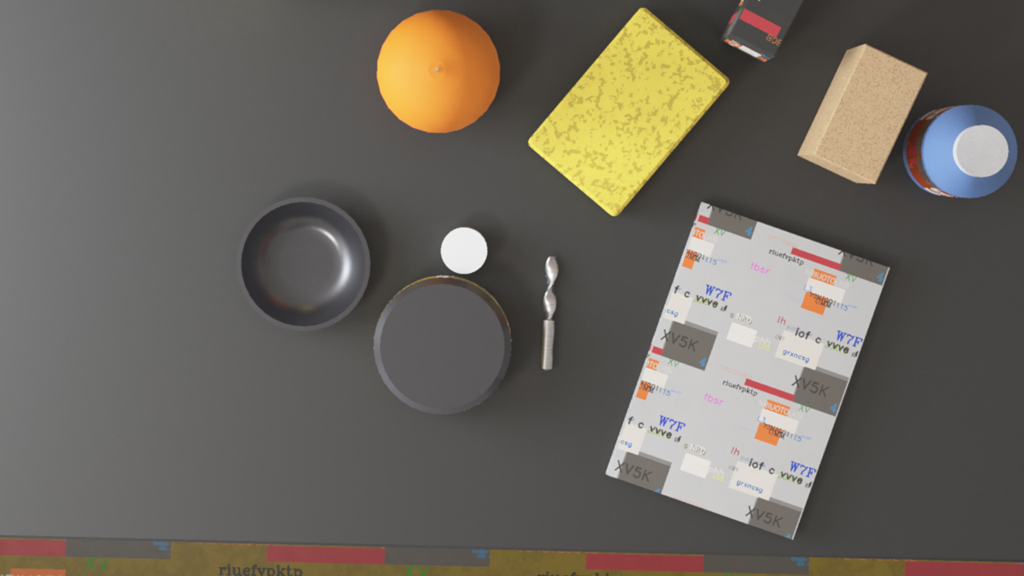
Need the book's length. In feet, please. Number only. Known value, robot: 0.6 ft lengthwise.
0.6

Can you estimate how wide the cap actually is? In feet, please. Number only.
0.1

